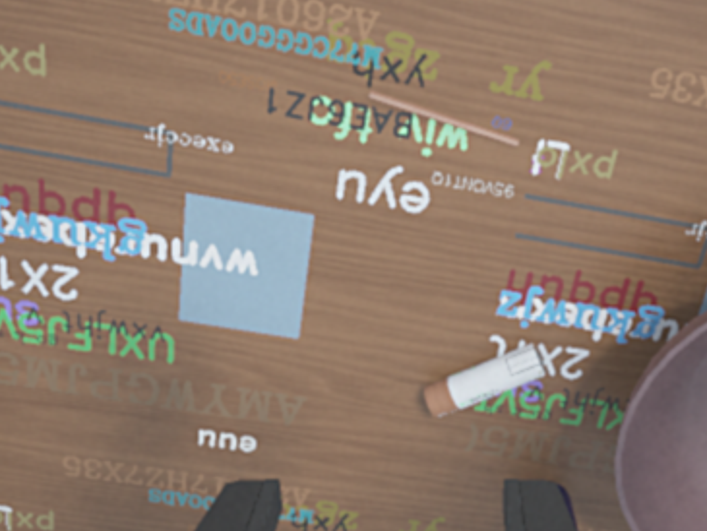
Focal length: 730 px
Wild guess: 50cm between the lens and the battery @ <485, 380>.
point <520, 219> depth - 36.5cm
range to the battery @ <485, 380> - 38.5cm
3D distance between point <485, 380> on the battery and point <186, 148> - 19.2cm
